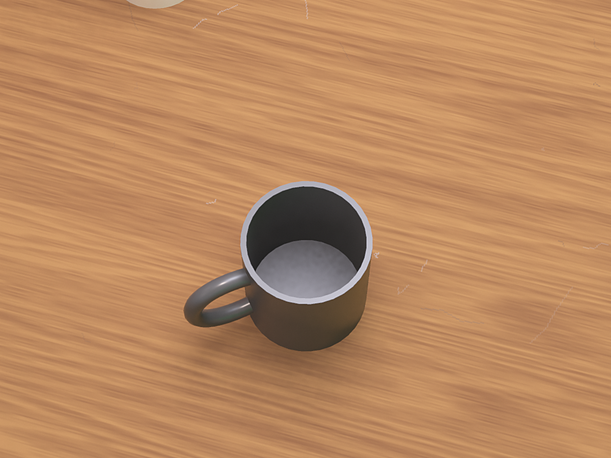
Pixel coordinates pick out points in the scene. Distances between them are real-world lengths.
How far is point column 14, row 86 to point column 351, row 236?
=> 23.3 cm
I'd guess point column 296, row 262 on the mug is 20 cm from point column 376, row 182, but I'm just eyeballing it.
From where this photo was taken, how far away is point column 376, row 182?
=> 87.9 cm
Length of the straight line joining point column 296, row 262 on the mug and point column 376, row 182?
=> 6.9 cm
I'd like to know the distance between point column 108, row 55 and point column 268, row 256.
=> 16.4 cm
